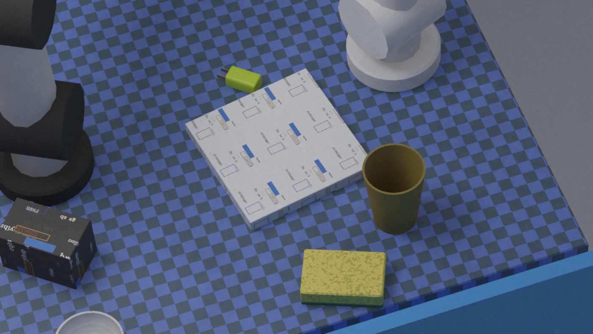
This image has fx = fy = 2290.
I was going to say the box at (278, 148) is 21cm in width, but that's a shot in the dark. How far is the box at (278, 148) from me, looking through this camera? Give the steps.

Physical size ≈ 19.9 cm
Edge pixels: (216, 178), (341, 118)
Apparent size = sqrt((341 - 216)^2 + (178 - 118)^2) = 139 px
Depth = focal length * physical size / apparent size = 2290 * 19.9 / 139 = 327.8 cm
